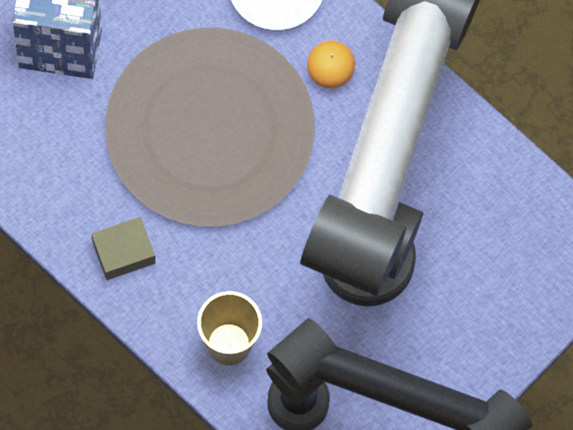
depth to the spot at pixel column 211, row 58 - 475 cm.
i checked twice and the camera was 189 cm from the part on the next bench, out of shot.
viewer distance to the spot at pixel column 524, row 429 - 443 cm.
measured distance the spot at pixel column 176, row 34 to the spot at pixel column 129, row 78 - 8 cm.
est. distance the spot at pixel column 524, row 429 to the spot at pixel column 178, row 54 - 70 cm.
